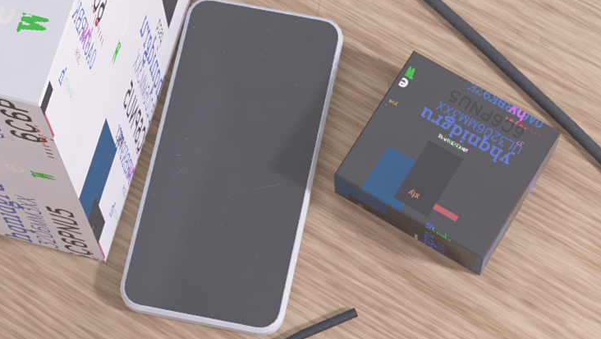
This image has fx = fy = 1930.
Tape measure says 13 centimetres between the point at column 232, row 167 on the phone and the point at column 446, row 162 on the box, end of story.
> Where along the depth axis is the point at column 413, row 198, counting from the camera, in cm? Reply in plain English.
It's 113 centimetres away.
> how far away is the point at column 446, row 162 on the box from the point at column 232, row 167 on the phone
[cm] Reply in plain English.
I get 13 centimetres.
